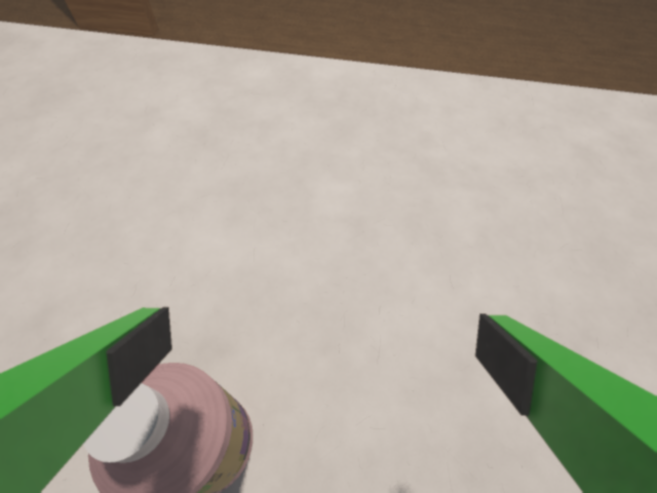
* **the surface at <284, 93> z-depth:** 49.6 cm
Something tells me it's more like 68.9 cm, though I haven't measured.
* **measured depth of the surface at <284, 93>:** 49.6 cm
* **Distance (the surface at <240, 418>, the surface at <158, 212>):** 24.6 cm
